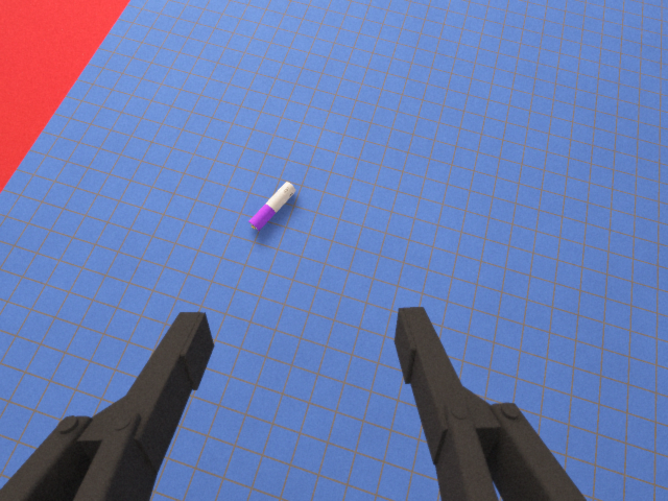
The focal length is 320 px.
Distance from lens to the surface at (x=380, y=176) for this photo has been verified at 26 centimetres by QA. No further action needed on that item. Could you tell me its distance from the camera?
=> 26 centimetres, as you mentioned.
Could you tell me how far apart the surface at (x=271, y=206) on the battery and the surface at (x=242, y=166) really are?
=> I get 5 centimetres.
